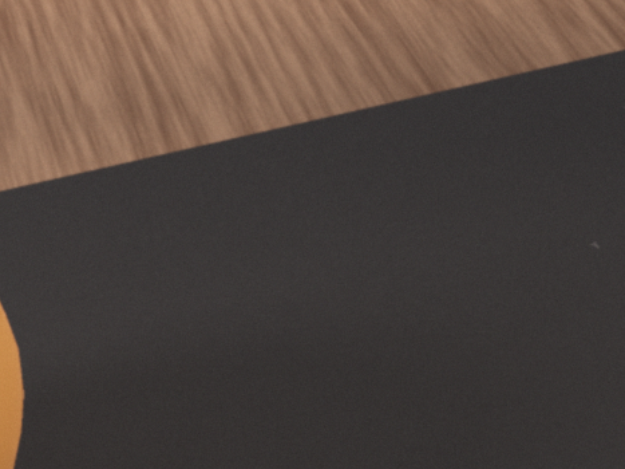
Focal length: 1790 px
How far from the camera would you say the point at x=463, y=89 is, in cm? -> 40.4
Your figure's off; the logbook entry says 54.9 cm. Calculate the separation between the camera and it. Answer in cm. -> 54.9
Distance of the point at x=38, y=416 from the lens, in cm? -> 42.2
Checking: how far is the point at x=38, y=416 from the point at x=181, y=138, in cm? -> 13.1
